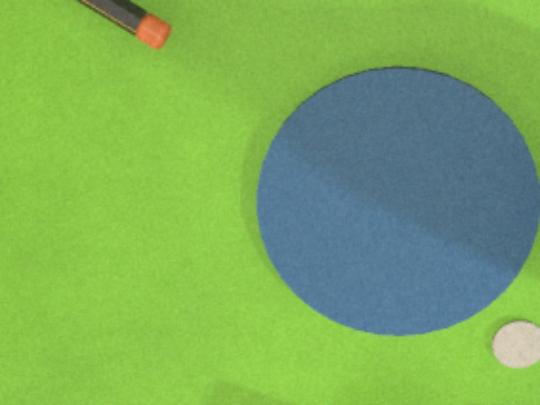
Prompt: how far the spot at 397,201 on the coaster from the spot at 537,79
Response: 6.4 cm.

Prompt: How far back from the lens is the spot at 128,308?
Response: 33.6 cm.

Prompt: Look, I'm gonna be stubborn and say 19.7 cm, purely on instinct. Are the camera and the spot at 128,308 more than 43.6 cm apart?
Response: No.

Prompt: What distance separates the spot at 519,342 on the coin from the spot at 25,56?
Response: 20.5 cm.

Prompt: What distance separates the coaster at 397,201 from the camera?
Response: 30.2 cm.

